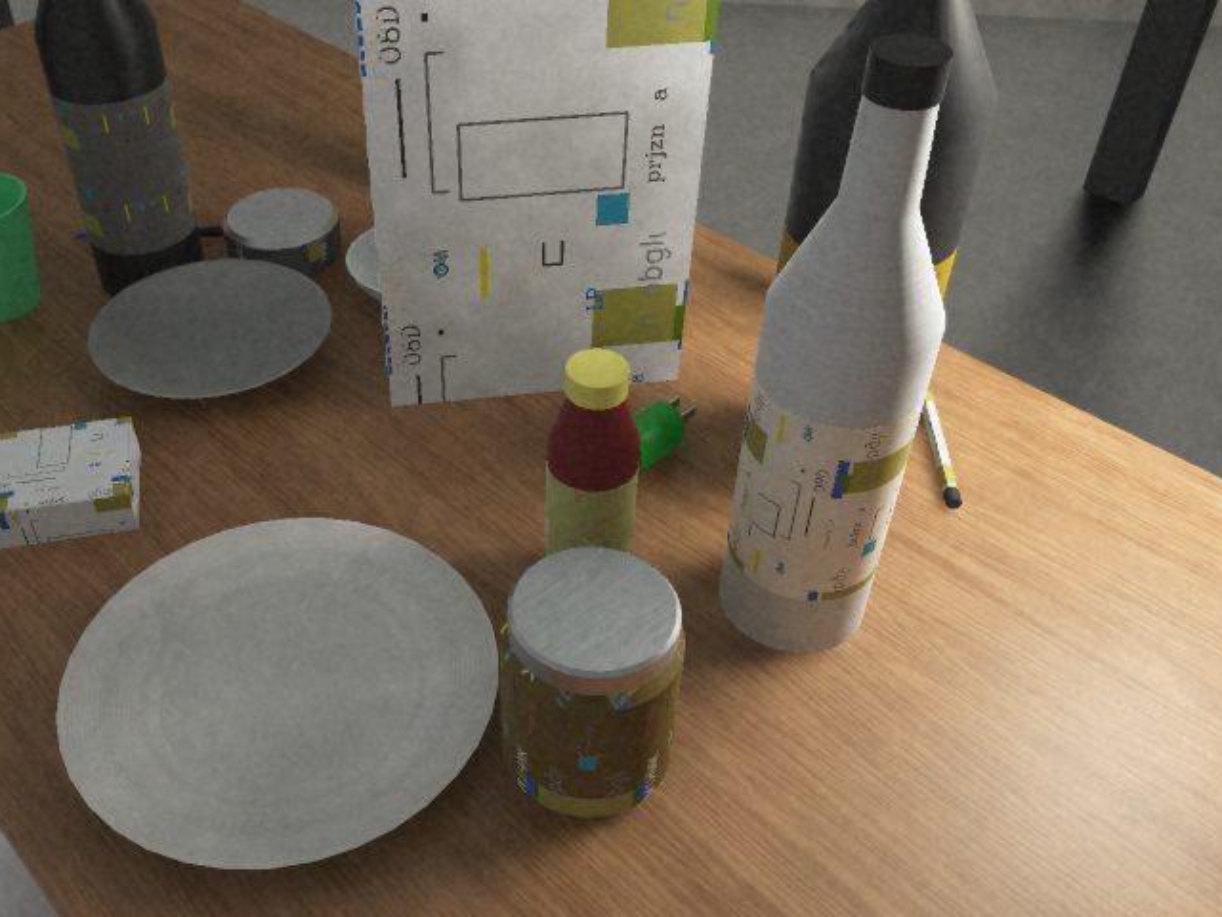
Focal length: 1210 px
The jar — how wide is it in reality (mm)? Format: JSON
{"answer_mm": 75}
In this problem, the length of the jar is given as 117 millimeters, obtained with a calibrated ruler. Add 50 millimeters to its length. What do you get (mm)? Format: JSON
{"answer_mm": 167}
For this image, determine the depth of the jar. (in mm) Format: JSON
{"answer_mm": 469}
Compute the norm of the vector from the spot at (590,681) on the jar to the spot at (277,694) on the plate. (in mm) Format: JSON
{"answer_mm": 182}
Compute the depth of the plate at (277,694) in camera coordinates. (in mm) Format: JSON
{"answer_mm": 580}
